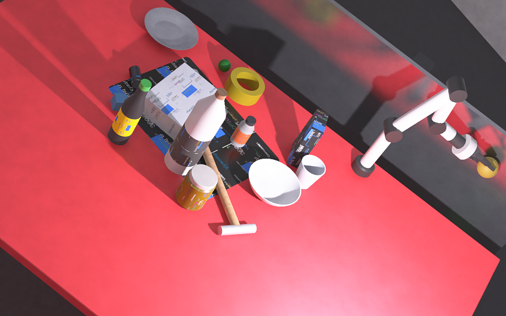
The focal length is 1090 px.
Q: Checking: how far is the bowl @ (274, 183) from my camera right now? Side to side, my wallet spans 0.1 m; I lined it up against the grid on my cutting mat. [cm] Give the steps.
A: Actual size ≈ 16.4 cm
Edges: (253, 162), (294, 202)
Apparent size = sqrt((294 - 253)^2 + (202 - 162)^2) = 57 px
Depth = focal length * actual size / apparent size = 1090 * 16.4 / 57 = 313.6 cm
